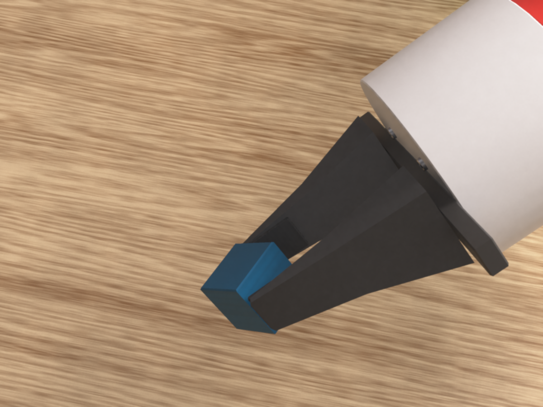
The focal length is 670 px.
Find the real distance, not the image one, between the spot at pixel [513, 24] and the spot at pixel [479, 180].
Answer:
48 mm
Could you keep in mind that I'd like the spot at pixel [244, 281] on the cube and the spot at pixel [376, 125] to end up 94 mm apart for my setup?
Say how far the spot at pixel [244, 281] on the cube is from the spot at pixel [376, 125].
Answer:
92 mm
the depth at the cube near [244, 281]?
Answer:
231 mm
